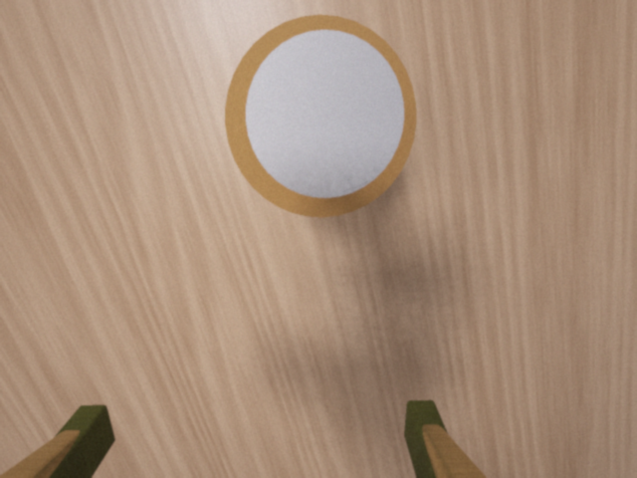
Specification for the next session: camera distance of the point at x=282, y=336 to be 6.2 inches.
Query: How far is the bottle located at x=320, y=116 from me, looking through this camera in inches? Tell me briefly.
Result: The camera sees the bottle located at x=320, y=116 at a depth of 2.6 inches.
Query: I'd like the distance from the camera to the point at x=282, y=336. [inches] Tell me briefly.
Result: Seen from the camera, the point at x=282, y=336 lies at a depth of 8.4 inches.
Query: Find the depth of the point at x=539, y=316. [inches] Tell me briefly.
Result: Relative to the camera, the point at x=539, y=316 sits at a depth of 8.3 inches.
